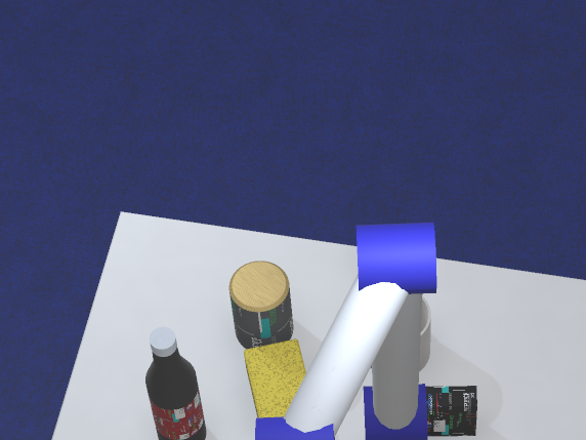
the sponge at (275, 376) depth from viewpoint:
2.5 meters.
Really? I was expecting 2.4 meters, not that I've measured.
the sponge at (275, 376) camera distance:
2.5 meters.
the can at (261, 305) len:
0.1 meters.
